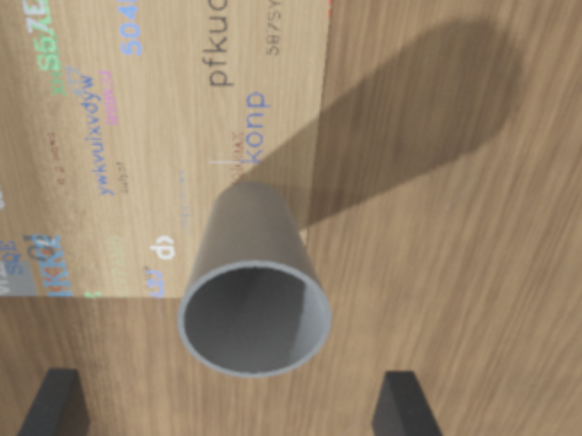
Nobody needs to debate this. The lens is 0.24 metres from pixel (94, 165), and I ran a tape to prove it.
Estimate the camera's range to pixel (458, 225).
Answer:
approximately 0.278 metres
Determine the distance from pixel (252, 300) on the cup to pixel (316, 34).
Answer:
approximately 0.122 metres
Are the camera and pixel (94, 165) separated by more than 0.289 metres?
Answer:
no
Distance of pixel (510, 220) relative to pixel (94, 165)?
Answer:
approximately 0.216 metres
